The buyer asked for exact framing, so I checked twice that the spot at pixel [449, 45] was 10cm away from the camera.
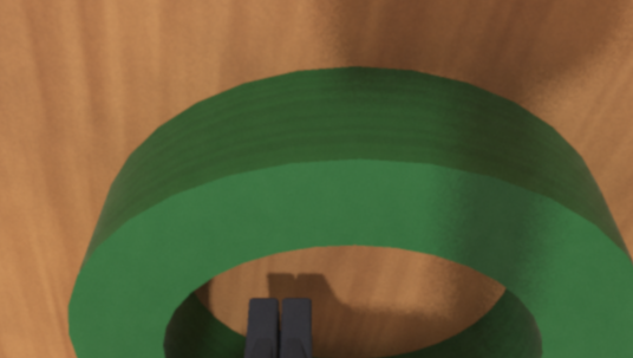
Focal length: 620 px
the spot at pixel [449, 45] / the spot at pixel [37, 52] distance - 7cm
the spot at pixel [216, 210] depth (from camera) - 9cm
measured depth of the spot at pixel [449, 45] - 10cm
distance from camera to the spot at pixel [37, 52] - 10cm
